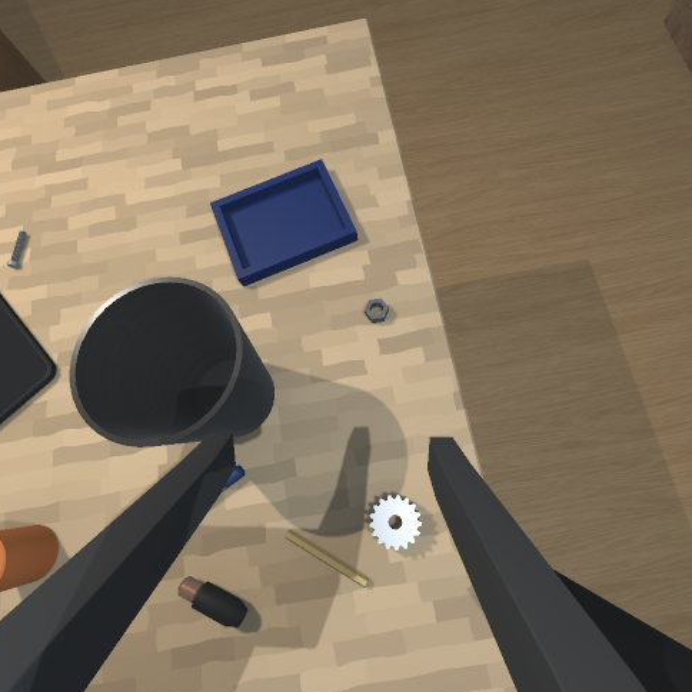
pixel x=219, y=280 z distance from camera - 328 mm
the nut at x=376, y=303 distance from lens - 300 mm
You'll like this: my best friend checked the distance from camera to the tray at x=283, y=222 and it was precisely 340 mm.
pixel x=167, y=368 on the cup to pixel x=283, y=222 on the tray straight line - 156 mm
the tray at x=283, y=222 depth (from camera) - 340 mm
